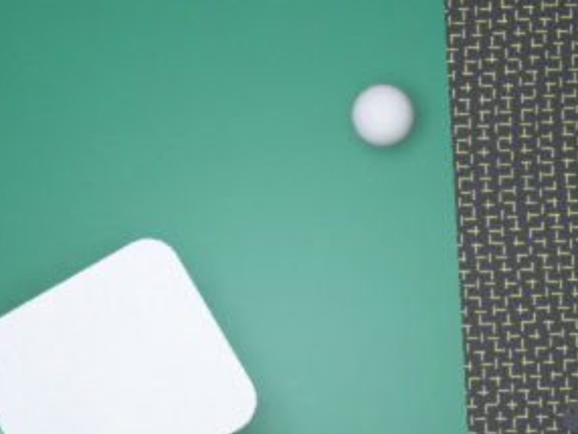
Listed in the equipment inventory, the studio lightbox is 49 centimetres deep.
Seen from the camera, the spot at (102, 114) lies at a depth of 223 centimetres.
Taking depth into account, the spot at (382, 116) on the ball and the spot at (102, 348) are 25 centimetres apart.
